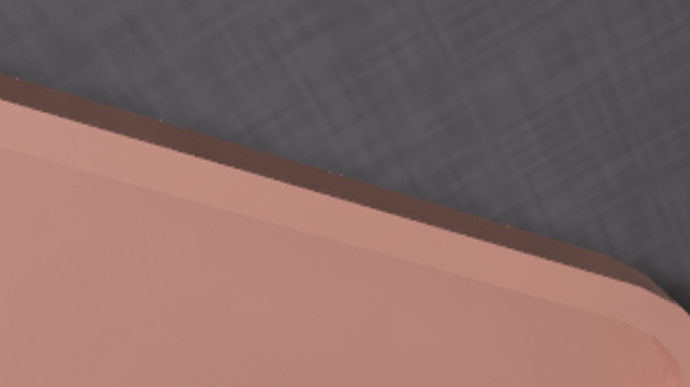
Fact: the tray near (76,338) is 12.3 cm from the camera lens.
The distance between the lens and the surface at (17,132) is 10 cm.
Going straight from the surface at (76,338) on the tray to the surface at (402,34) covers 7.5 cm.
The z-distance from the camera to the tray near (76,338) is 12.3 cm.
